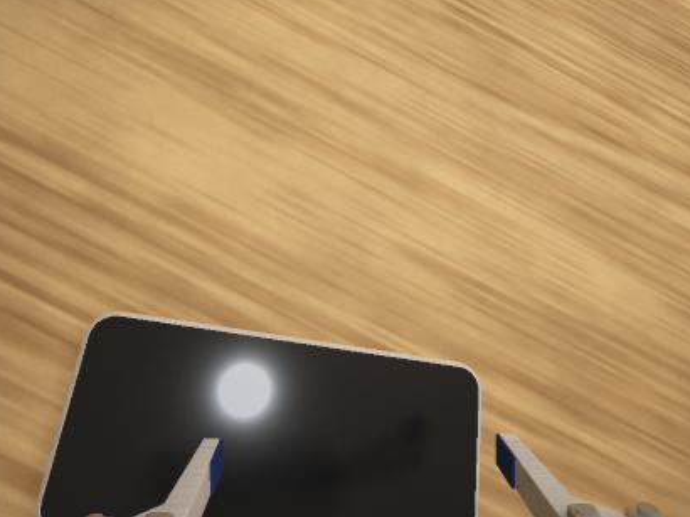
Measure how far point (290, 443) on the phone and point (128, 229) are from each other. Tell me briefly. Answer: Point (290, 443) on the phone and point (128, 229) are 108 millimeters apart.
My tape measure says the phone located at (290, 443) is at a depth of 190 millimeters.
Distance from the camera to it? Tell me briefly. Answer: The camera is separated from the phone located at (290, 443) by 190 millimeters.
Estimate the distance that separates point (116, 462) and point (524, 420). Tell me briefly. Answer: A string stretched from point (116, 462) to point (524, 420) would measure 162 millimeters.
